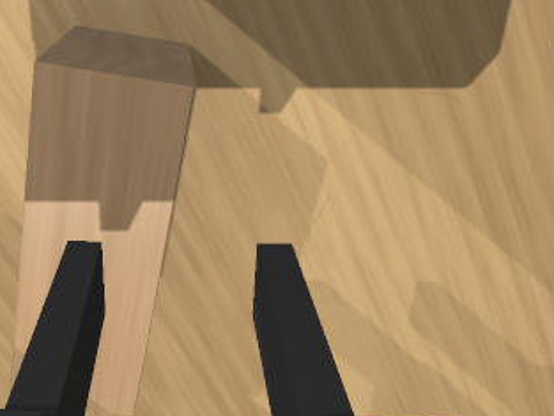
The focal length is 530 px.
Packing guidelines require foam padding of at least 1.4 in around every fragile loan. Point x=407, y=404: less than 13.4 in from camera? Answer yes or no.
yes
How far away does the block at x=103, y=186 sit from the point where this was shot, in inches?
5
